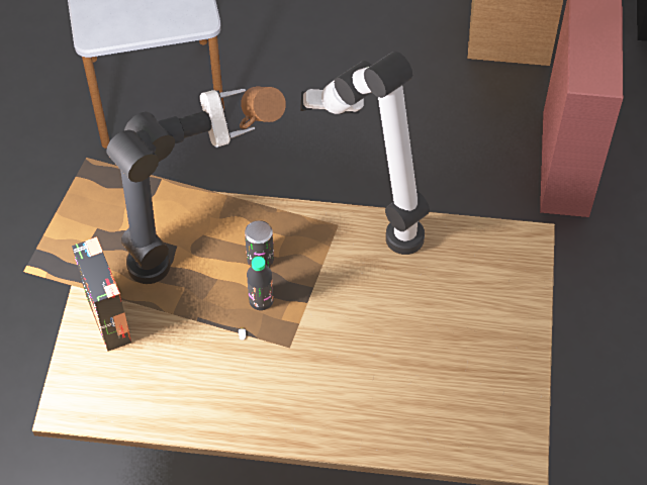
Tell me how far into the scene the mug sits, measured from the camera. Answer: approximately 2.99 meters
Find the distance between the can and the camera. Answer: approximately 3.09 meters
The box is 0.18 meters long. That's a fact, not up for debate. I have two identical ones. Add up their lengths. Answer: 0.36 meters
